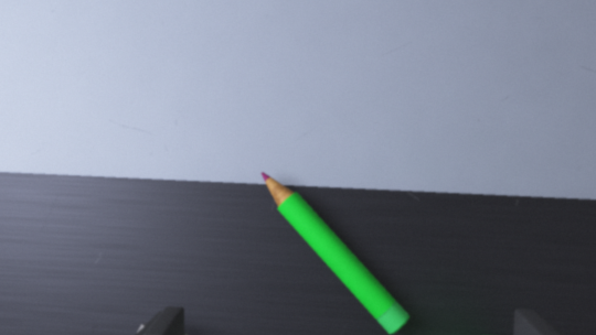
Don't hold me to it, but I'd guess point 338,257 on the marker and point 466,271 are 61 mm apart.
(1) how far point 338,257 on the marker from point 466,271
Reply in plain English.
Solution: About 81 mm, straight-line.
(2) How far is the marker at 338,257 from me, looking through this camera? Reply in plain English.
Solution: 304 mm.
